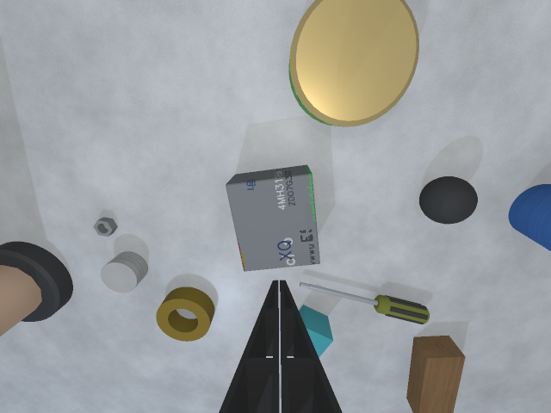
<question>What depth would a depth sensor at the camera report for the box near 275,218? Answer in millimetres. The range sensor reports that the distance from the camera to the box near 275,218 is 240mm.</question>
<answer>240mm</answer>
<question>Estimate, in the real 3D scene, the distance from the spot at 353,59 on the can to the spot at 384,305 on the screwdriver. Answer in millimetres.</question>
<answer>279mm</answer>
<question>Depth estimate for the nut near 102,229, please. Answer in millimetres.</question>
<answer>302mm</answer>
